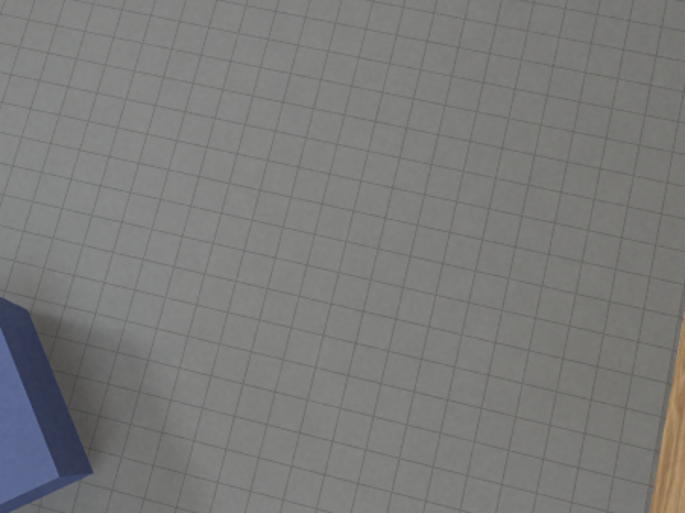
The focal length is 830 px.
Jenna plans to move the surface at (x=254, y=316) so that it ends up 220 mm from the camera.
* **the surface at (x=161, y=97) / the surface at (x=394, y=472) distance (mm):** 140
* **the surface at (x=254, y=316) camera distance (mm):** 255
